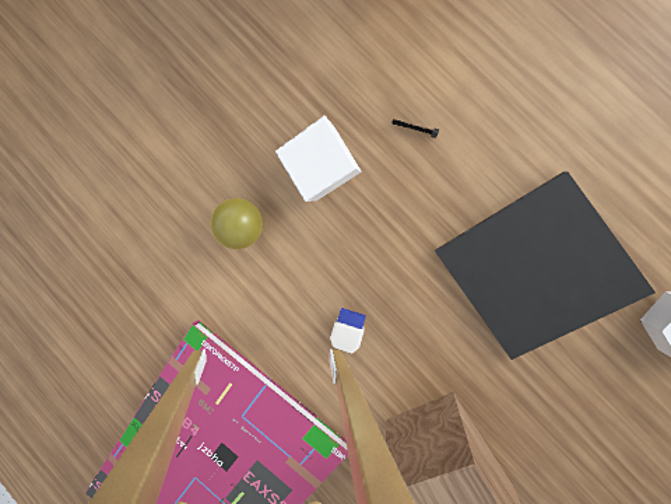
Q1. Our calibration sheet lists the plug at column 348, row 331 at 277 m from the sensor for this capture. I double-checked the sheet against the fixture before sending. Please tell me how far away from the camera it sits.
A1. That 277 m doesn't fit this picture. I'd estimate 277 millimeters.

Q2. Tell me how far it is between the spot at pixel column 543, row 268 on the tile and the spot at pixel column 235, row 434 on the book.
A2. approx. 277 millimeters

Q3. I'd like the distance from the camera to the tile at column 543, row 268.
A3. approx. 254 millimeters

